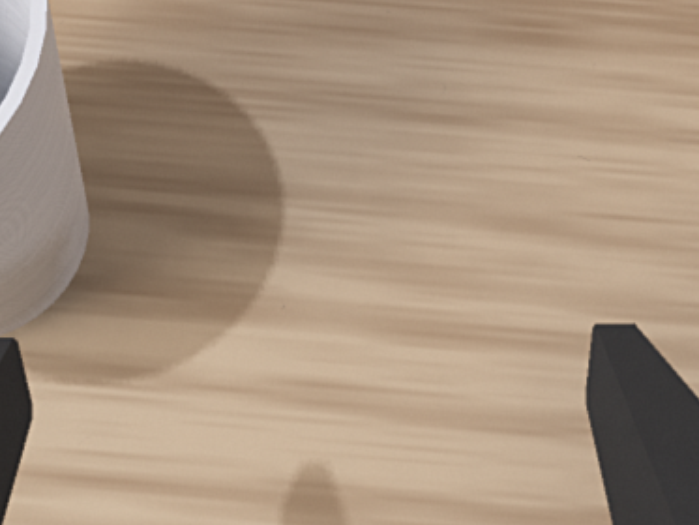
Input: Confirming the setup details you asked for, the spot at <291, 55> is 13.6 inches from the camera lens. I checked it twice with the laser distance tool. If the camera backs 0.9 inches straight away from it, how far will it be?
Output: 14.5 inches
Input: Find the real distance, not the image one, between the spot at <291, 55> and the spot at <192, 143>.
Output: About 1.7 inches
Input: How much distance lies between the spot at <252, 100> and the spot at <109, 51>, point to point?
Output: About 1.9 inches
